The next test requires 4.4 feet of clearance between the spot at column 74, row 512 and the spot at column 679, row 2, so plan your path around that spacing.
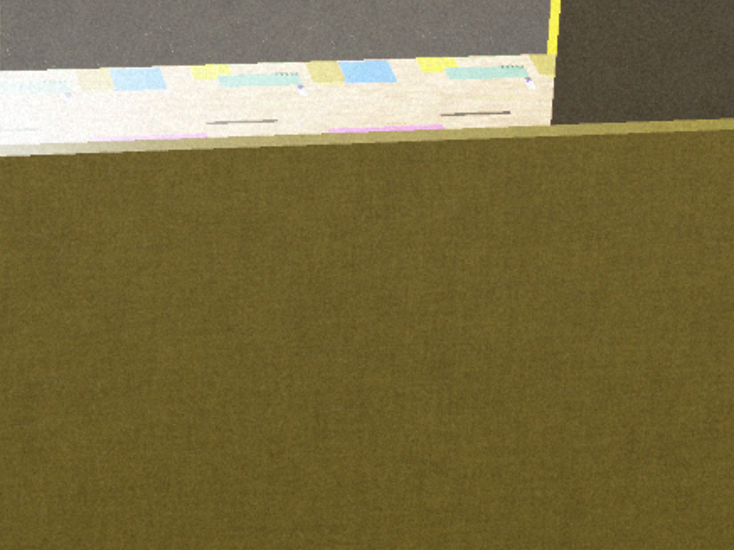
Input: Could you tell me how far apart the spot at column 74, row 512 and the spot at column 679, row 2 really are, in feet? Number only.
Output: 2.5
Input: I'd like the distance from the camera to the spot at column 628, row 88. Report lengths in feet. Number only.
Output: 10.9
